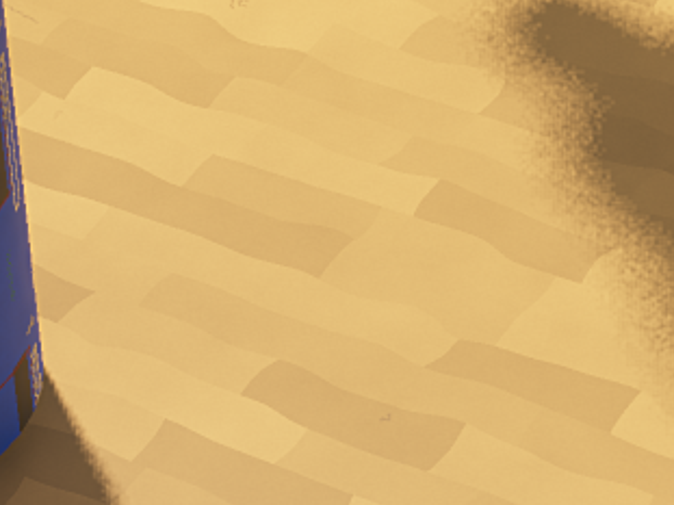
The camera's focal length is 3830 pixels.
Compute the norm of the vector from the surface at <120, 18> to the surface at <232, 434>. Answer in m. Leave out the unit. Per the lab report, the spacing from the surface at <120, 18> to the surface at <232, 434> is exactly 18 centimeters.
0.18
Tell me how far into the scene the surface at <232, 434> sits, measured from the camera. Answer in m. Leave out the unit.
0.984
